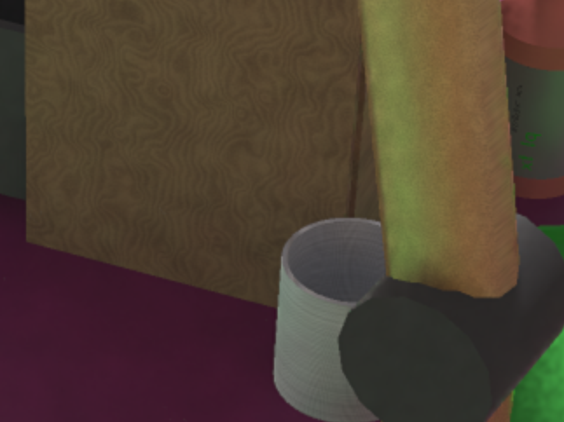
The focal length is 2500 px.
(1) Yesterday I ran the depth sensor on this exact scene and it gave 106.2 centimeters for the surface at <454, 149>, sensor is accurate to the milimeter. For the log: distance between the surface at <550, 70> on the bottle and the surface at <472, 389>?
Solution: 44.1 centimeters
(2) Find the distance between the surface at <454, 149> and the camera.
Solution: 106.2 centimeters
